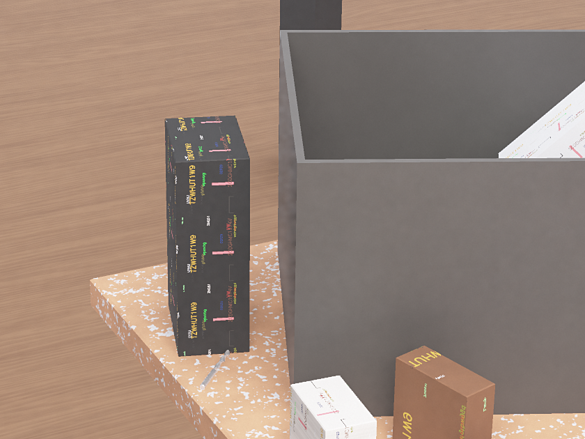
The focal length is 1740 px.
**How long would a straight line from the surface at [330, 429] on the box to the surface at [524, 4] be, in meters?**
~3.55m

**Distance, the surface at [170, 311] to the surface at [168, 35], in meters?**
~2.93m

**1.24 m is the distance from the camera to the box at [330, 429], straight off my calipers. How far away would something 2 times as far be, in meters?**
2.48m

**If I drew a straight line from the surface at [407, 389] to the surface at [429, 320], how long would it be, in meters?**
~0.07m

